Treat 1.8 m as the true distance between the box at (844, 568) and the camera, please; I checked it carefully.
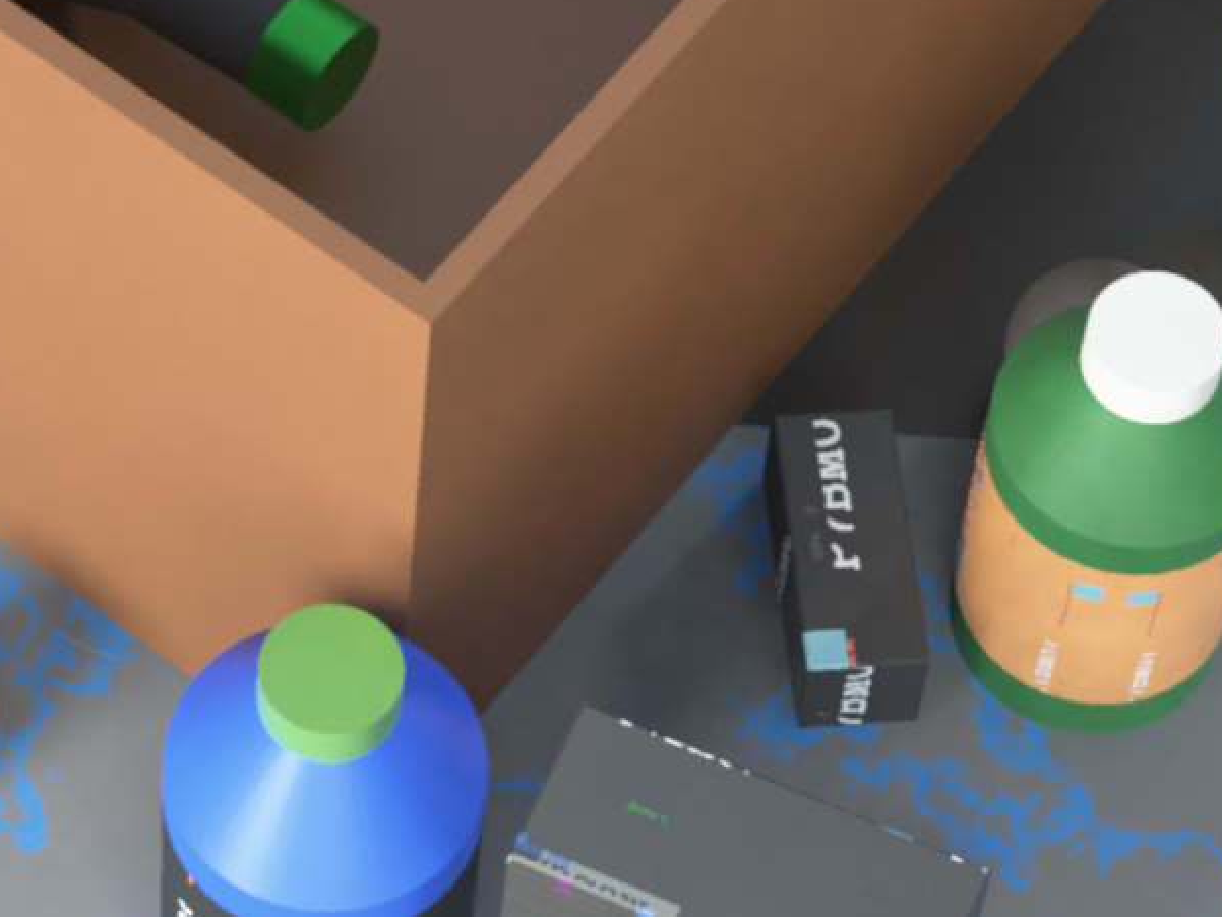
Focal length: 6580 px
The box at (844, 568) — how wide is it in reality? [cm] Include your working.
Depth ≈ 180.0 cm (from the question)
Edges: (778, 577), (913, 558)
Span in pixels = √((913 - 778)² + (577 - 558)²) = 136 px
Real span = depth × span in pixels / focal length = 180.0 × 136 / 6580 = 3.7 cm
